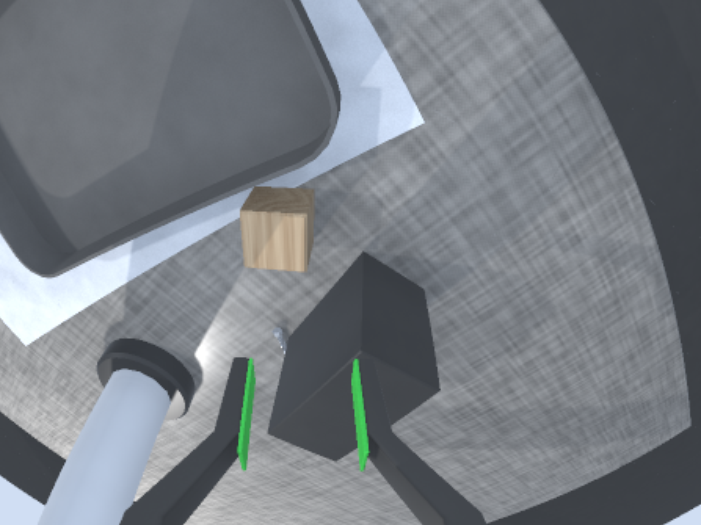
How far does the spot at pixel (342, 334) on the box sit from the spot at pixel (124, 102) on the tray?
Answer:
0.174 m
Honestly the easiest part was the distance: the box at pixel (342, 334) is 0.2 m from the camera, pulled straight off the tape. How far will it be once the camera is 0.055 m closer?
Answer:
0.145 m
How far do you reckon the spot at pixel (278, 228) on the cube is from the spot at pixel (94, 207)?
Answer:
0.135 m
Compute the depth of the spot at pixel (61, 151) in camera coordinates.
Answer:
0.204 m
